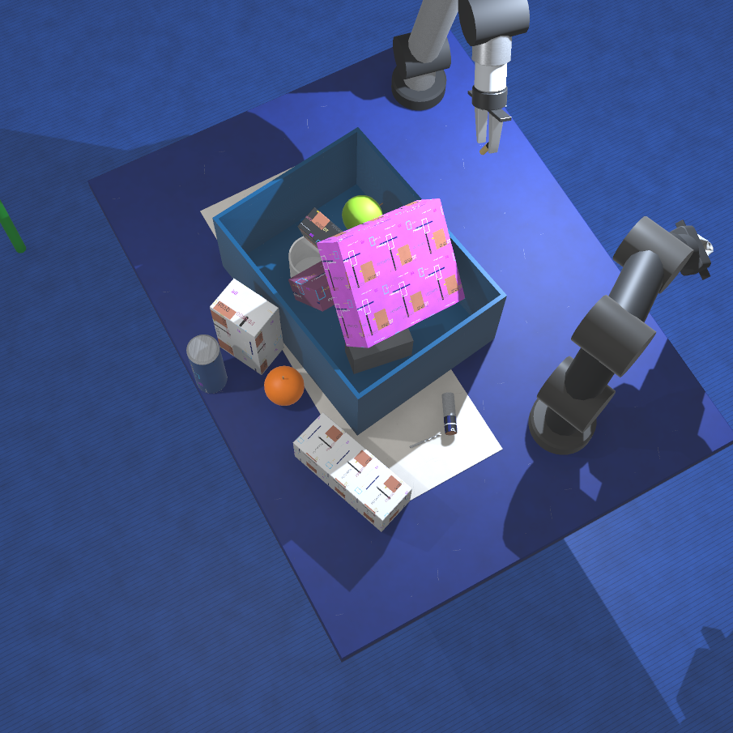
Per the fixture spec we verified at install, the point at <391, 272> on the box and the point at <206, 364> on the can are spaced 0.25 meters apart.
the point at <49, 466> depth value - 2.16 meters
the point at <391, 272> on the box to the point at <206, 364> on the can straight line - 0.25 meters
